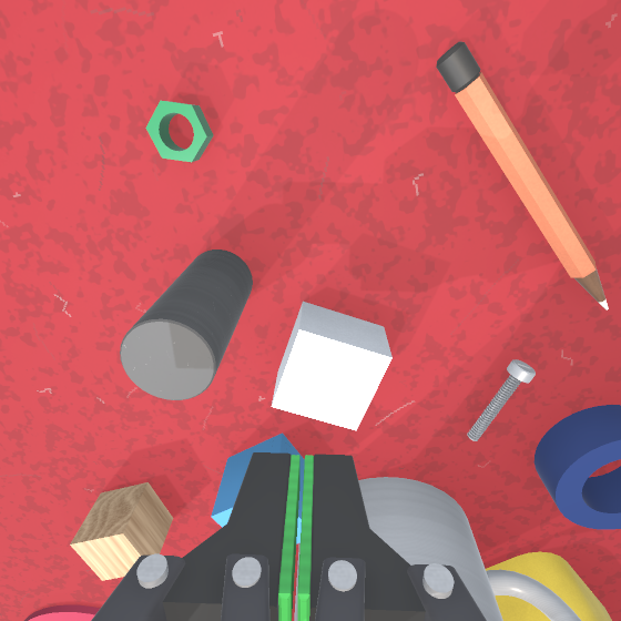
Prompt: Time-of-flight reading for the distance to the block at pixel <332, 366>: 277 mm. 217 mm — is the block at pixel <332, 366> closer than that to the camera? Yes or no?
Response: No

